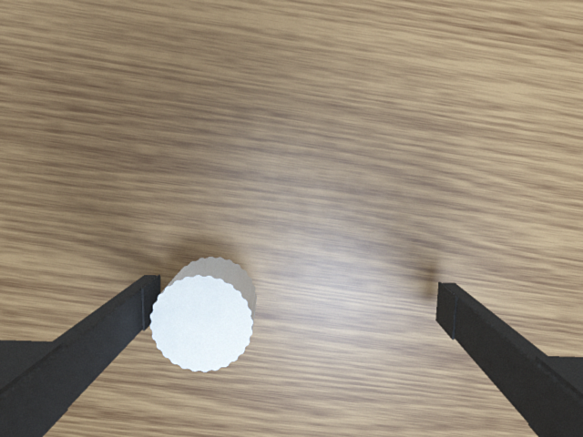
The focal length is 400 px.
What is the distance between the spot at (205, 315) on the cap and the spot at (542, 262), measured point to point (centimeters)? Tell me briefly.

Approximately 13.2 cm.

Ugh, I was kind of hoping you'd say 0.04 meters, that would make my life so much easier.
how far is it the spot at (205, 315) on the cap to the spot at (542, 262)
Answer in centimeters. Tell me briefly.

Just about 13.2 cm.

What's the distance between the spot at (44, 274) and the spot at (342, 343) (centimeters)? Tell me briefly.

Close to 12 cm.

